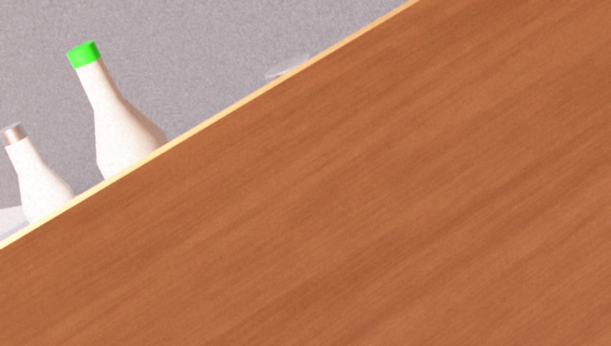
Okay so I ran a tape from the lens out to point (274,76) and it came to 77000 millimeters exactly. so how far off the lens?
About 1720 millimeters, going by the photo. Is 77000 millimeters a typo?
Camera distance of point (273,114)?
Approx. 1178 millimeters
